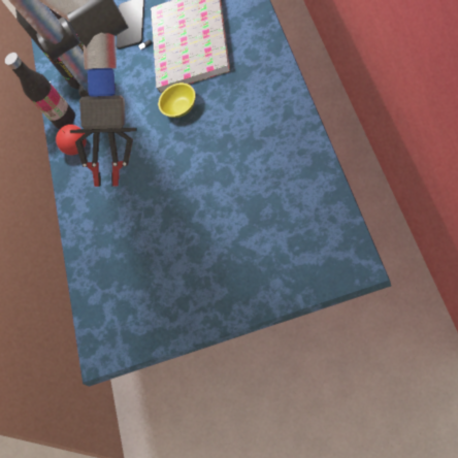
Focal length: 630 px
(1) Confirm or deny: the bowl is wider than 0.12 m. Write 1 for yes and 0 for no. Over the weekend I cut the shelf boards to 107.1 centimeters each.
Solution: 0
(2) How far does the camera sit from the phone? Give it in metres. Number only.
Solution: 1.57
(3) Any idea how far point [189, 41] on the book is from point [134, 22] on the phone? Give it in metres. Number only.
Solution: 0.19
